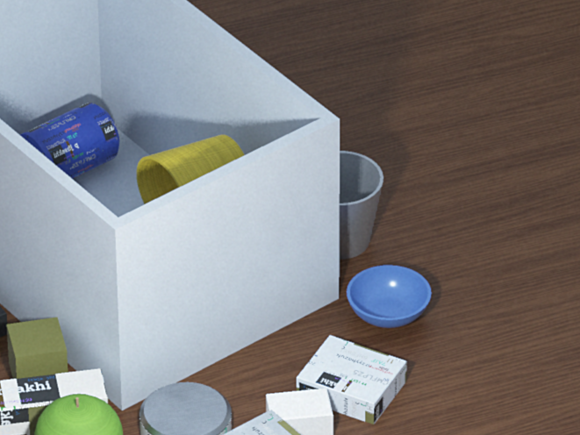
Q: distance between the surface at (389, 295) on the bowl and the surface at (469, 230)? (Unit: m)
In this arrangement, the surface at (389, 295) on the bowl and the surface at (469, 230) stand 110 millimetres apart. 0.11
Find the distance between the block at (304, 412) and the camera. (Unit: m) 3.46
